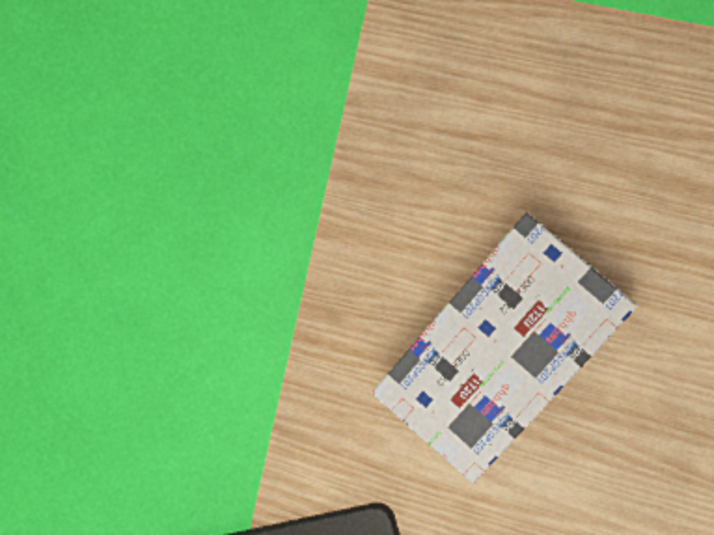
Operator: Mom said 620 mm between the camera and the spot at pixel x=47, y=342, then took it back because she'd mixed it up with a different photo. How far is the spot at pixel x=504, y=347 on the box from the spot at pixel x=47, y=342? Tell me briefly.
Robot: 297 mm or so.
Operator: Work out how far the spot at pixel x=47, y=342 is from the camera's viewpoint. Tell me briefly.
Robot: 515 mm, roughly.
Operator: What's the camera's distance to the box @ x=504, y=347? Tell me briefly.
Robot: Depth: 400 mm.
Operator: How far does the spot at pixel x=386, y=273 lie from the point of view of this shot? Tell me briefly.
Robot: 453 mm.
